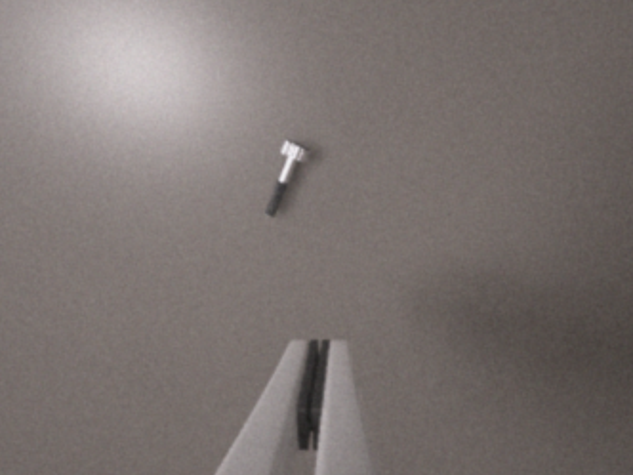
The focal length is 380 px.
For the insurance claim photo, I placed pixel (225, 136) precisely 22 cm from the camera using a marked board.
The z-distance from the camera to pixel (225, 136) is 22 cm.
